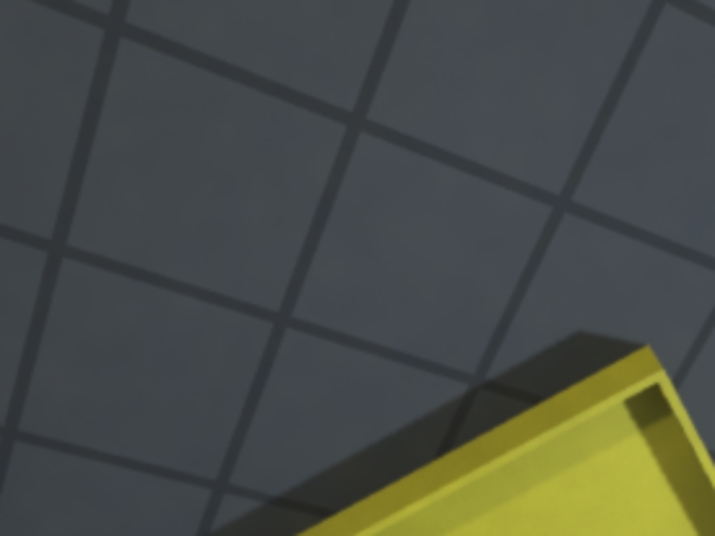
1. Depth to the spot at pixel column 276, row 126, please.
19.7 centimeters
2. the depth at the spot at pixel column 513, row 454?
21.4 centimeters
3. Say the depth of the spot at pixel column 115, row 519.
23.6 centimeters
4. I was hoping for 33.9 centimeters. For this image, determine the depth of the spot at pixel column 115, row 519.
23.6 centimeters
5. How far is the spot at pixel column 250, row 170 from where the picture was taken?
20.1 centimeters
